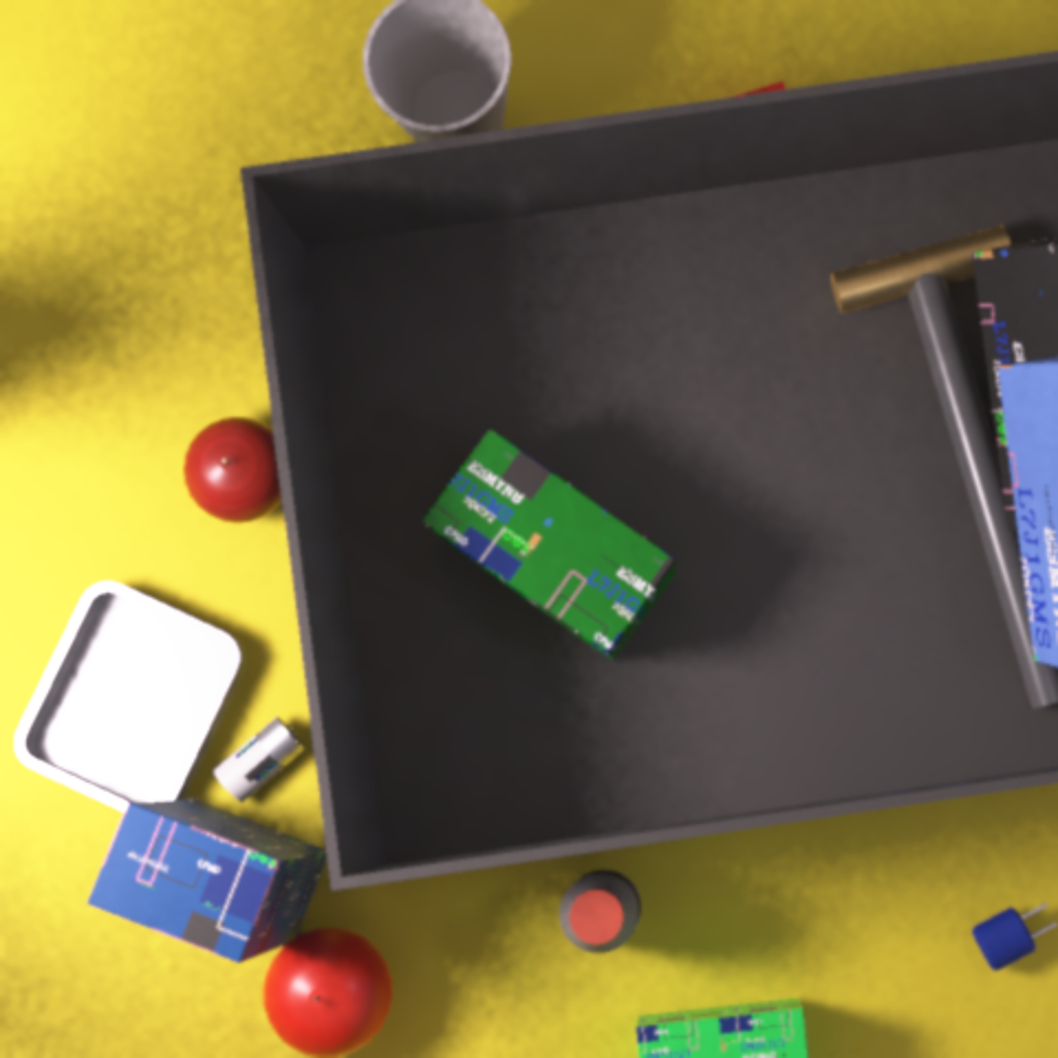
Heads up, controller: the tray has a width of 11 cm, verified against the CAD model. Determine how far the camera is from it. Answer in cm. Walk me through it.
True size ≈ 11.0 cm (given)
Endpoints: (52, 663), (211, 739)
Size in pixels = √((211 - 52)² + (739 - 663)²) = 176 px
Focal length ≈ 2250 px
Depth = focal length × true size / size in pixels = 2250 × 11.0 / 176 = 140.6 cm
